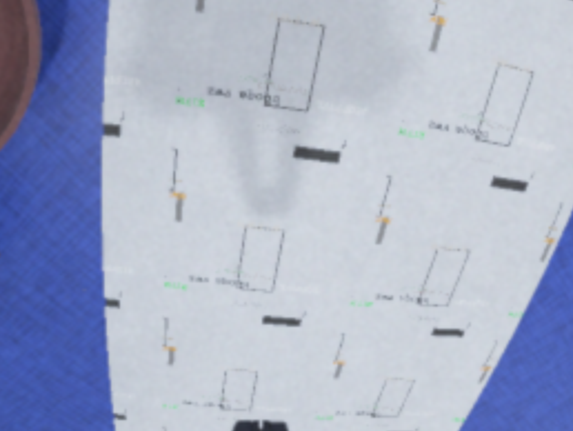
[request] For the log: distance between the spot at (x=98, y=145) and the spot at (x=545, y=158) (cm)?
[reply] 18.7 cm.
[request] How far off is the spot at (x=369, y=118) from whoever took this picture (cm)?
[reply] 20.4 cm.
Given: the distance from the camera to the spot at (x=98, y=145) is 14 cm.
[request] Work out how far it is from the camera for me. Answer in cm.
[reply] 14 cm.
